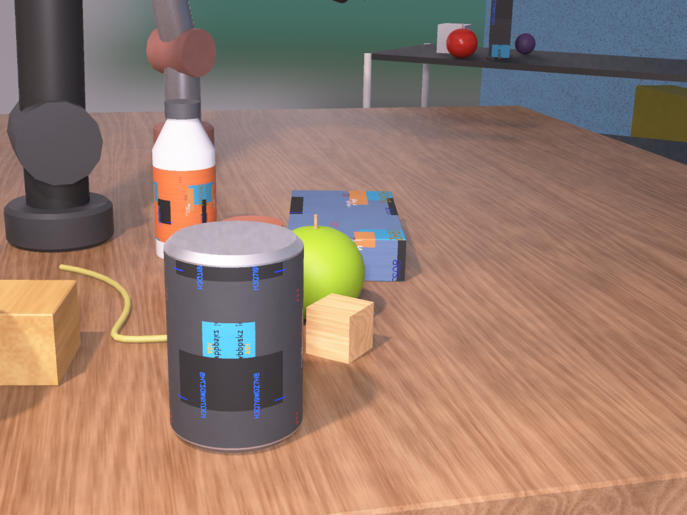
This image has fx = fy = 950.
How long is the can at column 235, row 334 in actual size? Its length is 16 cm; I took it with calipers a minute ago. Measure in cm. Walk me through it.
Real size ≈ 16.0 cm (given)
Answer: 16.0 cm
